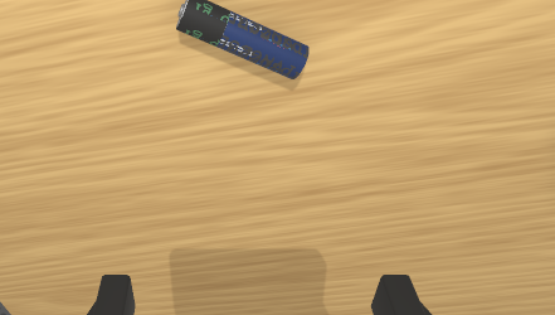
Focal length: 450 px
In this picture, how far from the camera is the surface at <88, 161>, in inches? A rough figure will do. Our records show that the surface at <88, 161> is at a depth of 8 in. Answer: 8
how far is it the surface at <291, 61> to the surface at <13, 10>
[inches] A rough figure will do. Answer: 4
